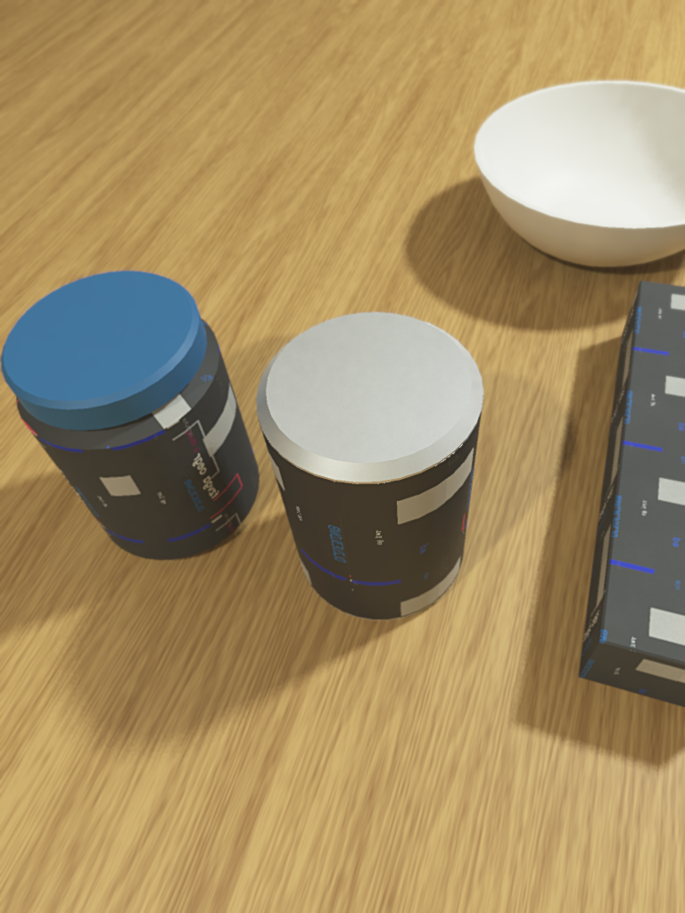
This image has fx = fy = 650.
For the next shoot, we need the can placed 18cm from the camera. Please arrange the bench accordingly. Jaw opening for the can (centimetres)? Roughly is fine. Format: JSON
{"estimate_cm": 7}

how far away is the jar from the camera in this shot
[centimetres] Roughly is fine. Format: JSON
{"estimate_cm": 22}

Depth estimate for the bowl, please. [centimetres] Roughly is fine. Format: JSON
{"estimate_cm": 44}

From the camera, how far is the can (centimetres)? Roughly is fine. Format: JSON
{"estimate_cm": 19}

